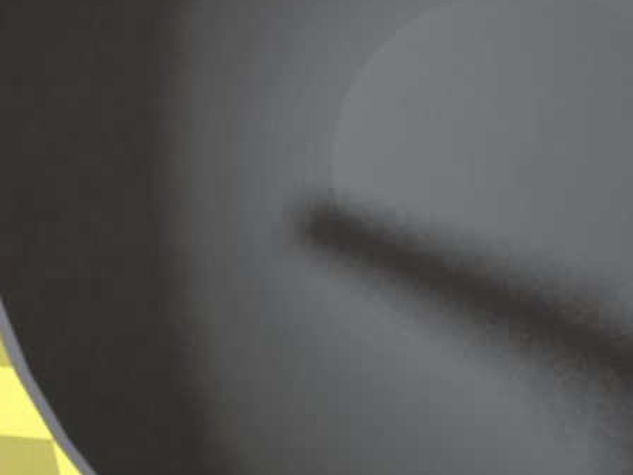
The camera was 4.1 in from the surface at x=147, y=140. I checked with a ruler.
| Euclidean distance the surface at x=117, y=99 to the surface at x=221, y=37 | 0.7 in |
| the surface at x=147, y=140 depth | 4.1 in |
